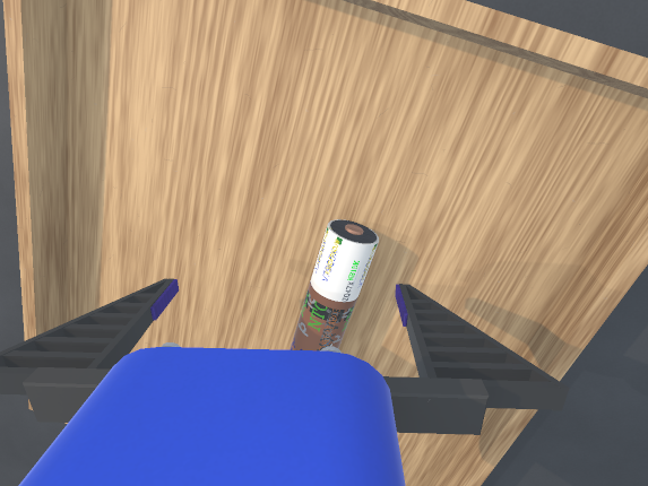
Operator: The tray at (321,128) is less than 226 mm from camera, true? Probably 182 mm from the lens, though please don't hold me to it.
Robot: yes
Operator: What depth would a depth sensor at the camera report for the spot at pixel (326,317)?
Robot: around 155 mm
